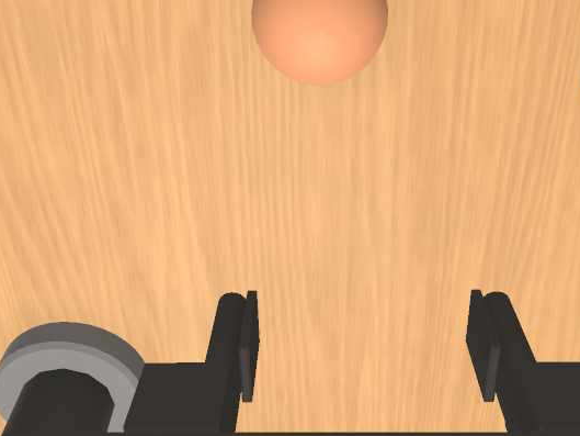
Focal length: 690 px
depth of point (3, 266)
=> 38.9 centimeters
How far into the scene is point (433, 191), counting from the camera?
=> 36.4 centimeters
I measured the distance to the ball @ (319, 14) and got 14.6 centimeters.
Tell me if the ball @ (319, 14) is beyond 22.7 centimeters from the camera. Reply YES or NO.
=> NO
